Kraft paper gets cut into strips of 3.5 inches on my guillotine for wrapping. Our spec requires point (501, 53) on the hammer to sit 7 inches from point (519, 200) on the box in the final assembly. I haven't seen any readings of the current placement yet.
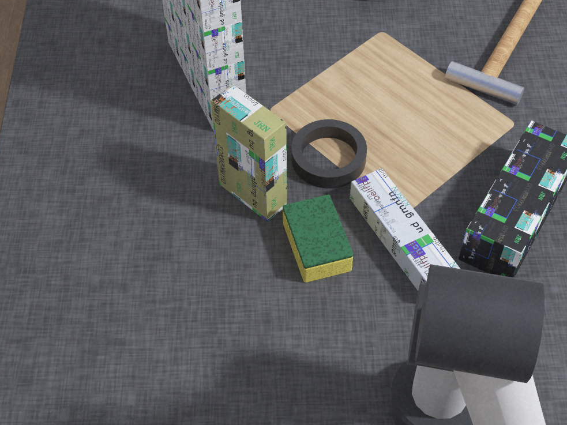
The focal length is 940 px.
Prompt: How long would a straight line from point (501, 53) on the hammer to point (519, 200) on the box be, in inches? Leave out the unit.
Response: 11.9

